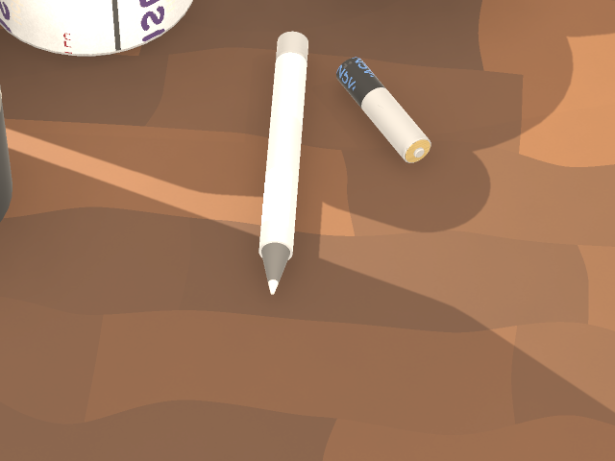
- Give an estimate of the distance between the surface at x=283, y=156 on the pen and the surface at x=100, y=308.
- 8 cm.
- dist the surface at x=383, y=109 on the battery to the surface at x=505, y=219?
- 5.6 cm.
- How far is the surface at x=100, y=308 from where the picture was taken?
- 72.7 cm.
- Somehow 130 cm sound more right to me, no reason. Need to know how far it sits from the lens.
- 72.7 cm.
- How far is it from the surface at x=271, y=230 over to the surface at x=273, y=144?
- 3.8 cm.
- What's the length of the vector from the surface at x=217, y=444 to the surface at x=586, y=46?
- 20.9 cm.
